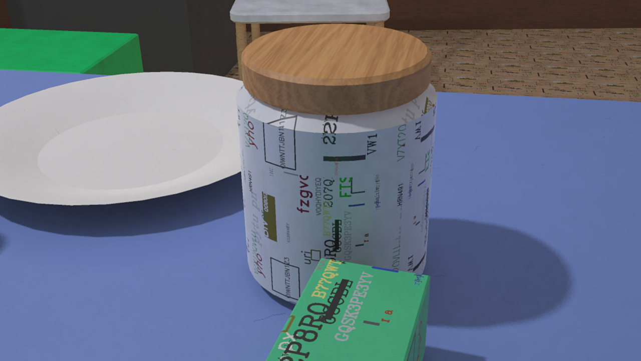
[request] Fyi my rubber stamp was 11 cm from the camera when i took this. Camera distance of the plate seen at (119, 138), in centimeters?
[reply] around 47.6 cm
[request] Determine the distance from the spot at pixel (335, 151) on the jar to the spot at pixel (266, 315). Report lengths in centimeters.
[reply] around 8.9 cm
